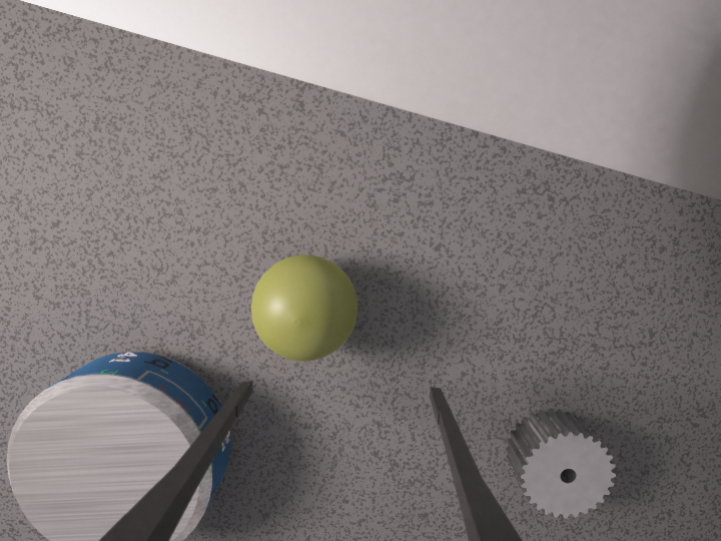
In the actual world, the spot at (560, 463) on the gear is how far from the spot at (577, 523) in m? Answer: Approximately 0.055 m
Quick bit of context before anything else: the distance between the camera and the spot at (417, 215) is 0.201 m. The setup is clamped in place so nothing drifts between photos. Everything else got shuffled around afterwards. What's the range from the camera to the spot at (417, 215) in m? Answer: 0.201 m
